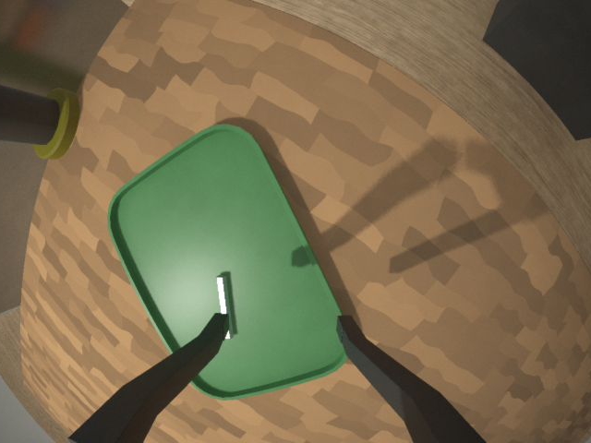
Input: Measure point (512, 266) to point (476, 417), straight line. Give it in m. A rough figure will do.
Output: I'd say 0.19 metres.
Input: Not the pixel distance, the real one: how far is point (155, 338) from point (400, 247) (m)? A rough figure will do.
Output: Somewhere around 0.25 metres.
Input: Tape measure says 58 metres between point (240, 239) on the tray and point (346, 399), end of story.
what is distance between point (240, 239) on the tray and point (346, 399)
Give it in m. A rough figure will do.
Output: About 0.19 metres, going by the photo. Is 58 metres a typo?
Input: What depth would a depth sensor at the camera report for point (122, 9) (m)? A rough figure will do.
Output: Somewhere near 0.34 metres.
